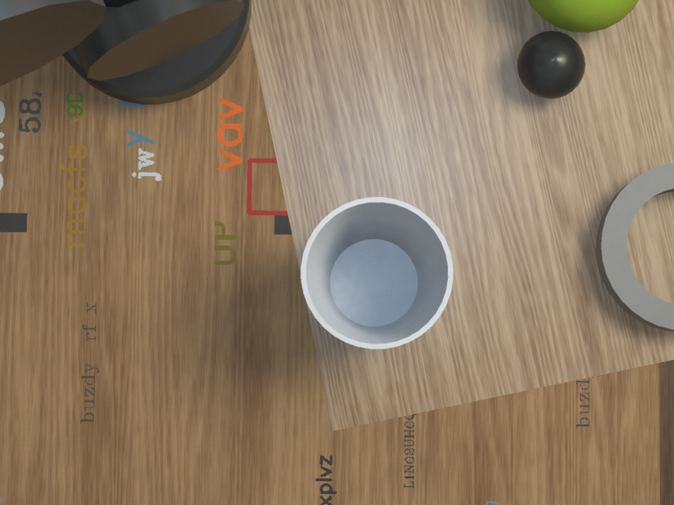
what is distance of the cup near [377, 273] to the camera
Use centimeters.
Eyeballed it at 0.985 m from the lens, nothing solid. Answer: The distance between the lens and the cup near [377, 273] is 113.2 cm.
